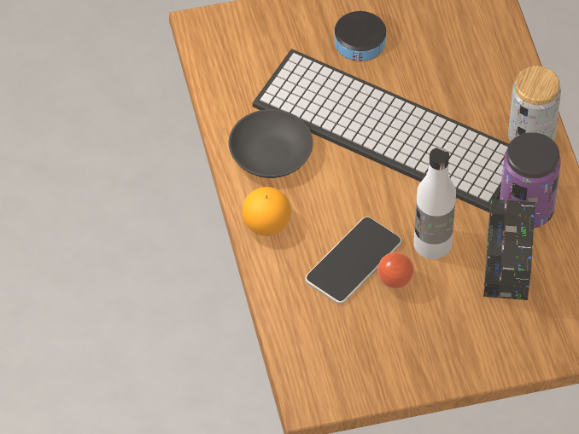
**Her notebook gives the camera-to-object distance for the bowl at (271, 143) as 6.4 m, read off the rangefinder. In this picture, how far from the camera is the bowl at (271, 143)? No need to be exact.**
6.4 m

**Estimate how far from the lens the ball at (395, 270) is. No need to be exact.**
6.1 m

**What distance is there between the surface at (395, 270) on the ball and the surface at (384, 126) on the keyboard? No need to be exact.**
0.4 m

